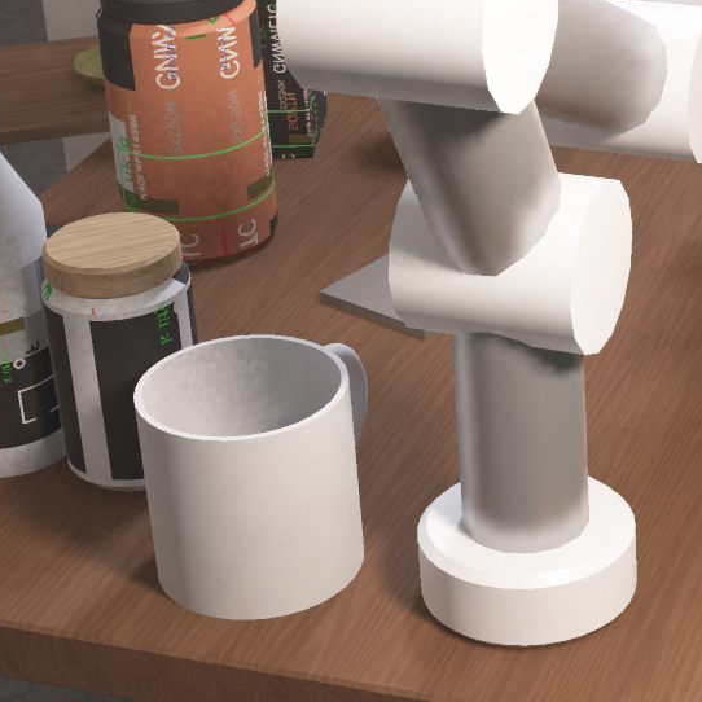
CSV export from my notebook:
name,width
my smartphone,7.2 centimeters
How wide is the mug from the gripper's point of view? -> 8.6 centimeters
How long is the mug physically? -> 12.2 centimeters
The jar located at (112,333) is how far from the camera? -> 99.3 centimeters
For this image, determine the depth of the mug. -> 91.6 centimeters
